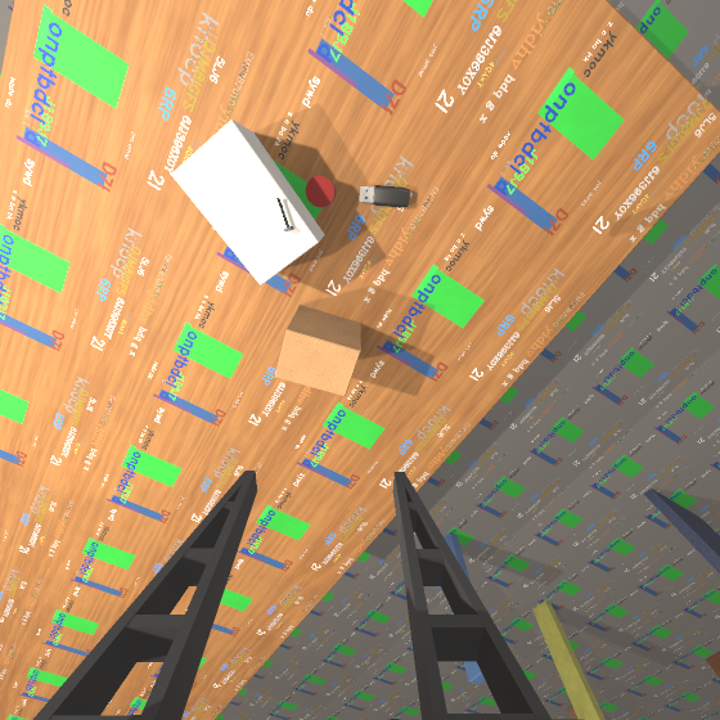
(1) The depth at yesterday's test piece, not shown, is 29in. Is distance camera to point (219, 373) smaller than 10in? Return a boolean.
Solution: False
